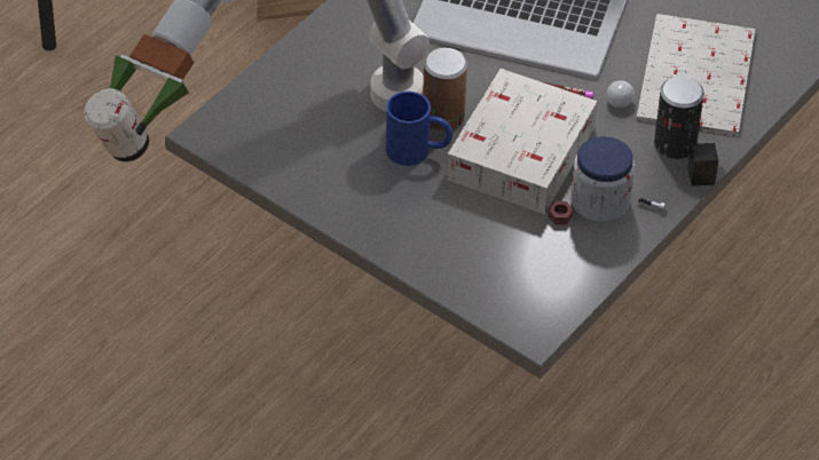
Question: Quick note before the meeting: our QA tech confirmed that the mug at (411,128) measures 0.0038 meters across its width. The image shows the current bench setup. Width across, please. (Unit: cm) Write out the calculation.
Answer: 0.0038 meters can't be right, so I'll go by the picture.
Depth ≈ 417.9 cm
Opposite edges: (386, 128), (450, 128)
Size in pixels = 450 − 386 = 64 px
Focal length ≈ 2780 px
Real size = depth × size in pixels ÷ focal length = 417.9 × 64 ÷ 2780 = 9.6 cm
